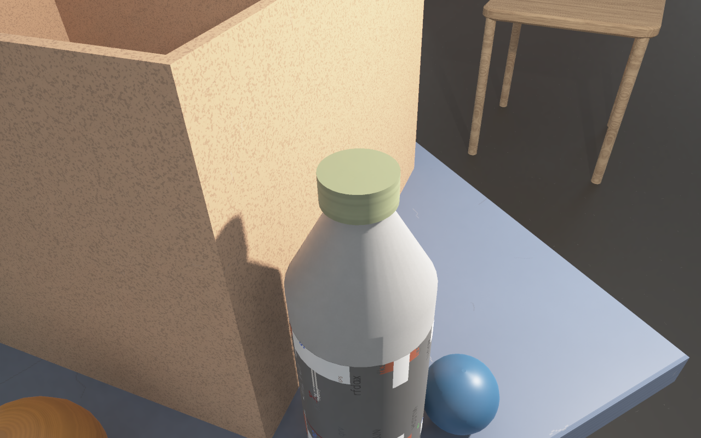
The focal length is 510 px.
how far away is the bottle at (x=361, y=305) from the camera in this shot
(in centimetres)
18.7 centimeters
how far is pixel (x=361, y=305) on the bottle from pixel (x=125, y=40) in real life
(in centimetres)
47.2 centimeters
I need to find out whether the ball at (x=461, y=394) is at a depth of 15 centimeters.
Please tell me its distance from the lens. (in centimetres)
26.3 centimeters
